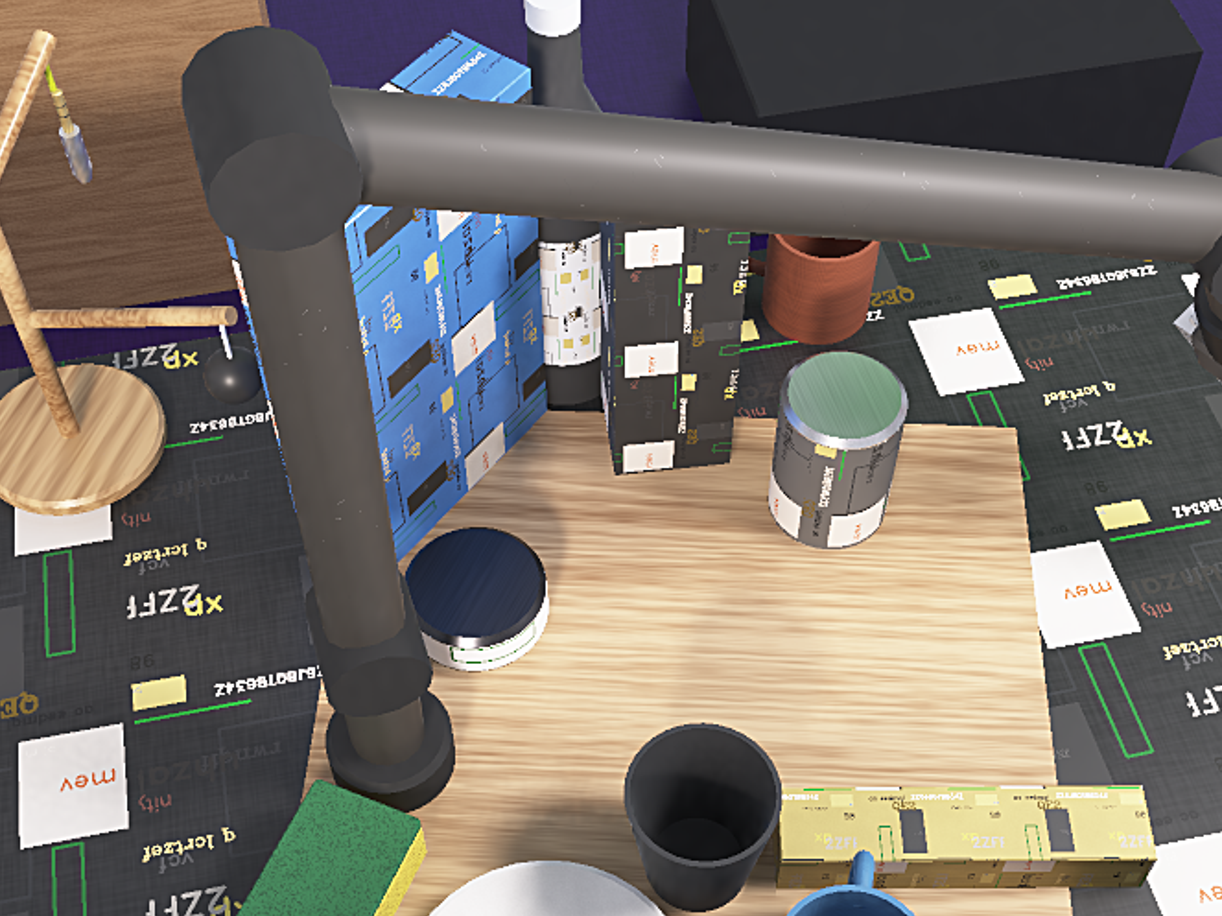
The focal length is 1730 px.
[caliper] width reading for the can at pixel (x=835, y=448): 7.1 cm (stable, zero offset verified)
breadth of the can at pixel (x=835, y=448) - 7.1 cm
